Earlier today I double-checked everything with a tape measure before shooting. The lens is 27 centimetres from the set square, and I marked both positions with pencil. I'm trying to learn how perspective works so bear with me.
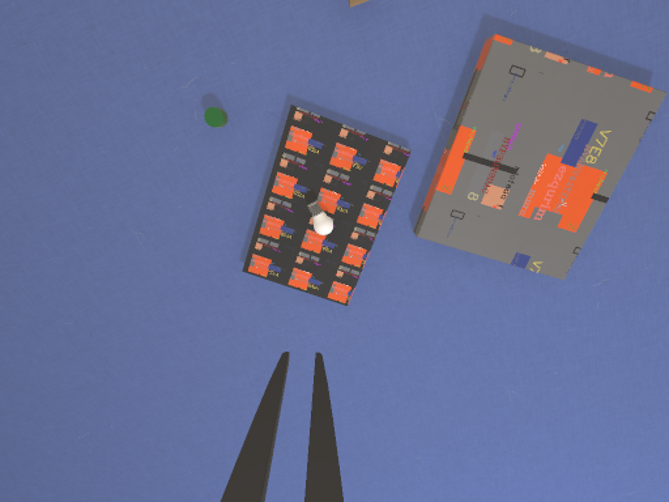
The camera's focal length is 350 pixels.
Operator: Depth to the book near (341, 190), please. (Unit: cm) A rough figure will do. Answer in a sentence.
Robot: The camera sees the book near (341, 190) at a depth of 42 centimetres.
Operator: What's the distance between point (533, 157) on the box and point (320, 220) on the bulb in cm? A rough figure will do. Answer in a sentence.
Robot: From point (533, 157) on the box to point (320, 220) on the bulb it is 24 centimetres.
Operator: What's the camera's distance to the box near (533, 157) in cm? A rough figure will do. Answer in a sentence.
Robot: The box near (533, 157) sits 39 centimetres from the camera.
